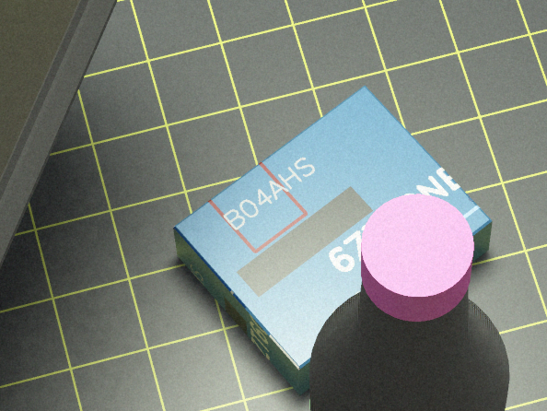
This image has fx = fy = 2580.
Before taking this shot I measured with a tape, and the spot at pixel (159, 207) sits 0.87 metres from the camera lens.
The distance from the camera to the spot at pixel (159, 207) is 0.87 metres.
